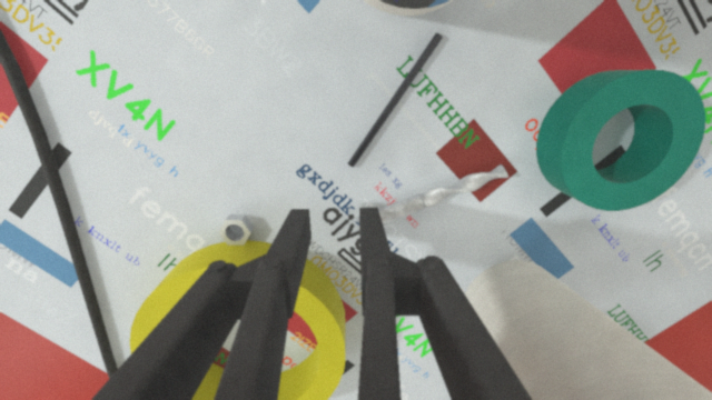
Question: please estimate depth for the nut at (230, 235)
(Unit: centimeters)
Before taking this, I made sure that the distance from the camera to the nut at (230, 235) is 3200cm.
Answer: That 3200cm doesn't fit this picture. I'd estimate 15.9cm.

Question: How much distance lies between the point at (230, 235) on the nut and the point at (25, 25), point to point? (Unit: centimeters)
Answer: 11.2cm

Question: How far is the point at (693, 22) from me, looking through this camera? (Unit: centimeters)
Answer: 13.7cm

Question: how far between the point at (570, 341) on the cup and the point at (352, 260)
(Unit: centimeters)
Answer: 9.5cm

